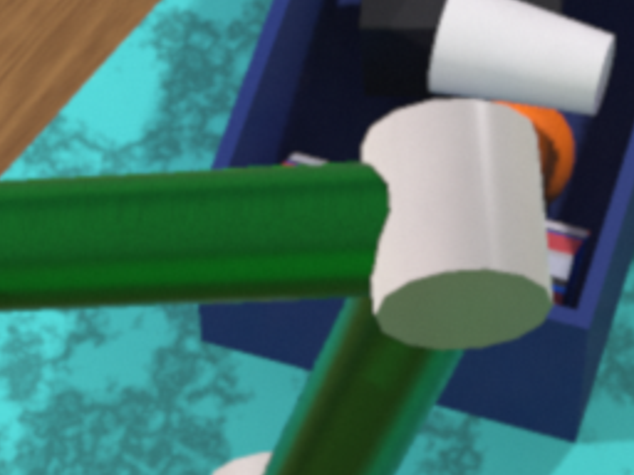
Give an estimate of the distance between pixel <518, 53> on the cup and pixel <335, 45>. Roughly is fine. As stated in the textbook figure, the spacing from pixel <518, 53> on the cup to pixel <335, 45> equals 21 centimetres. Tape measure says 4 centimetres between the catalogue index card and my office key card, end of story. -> 21 centimetres
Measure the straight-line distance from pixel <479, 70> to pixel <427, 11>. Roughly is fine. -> 8 centimetres
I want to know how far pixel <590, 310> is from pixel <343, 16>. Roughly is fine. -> 34 centimetres
